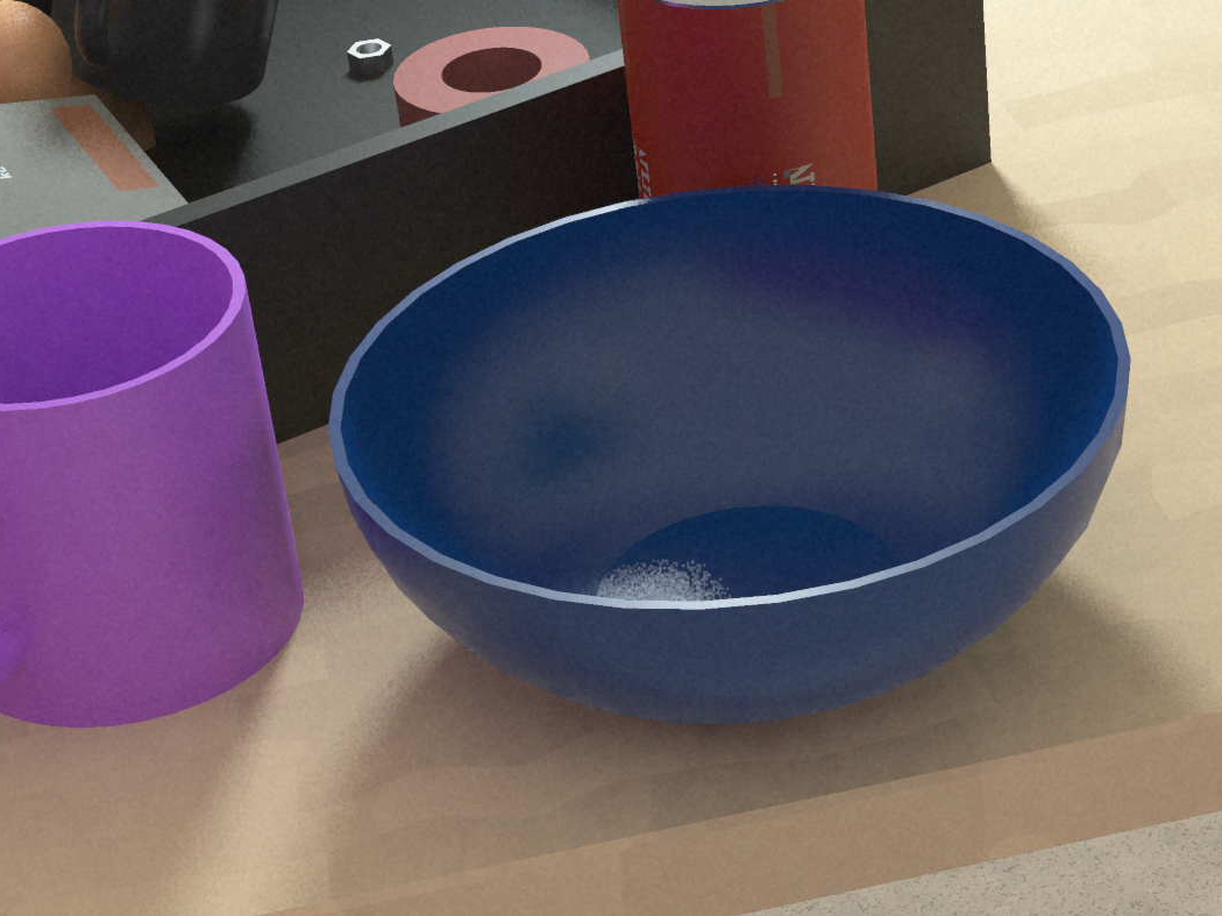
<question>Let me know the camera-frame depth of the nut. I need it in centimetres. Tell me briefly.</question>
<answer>Around 111.6 cm.</answer>
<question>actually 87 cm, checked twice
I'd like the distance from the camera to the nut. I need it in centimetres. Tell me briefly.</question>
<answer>Based on your figure, 87 cm.</answer>
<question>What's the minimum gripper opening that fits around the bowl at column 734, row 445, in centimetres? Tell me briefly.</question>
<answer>14.2 cm wide.</answer>
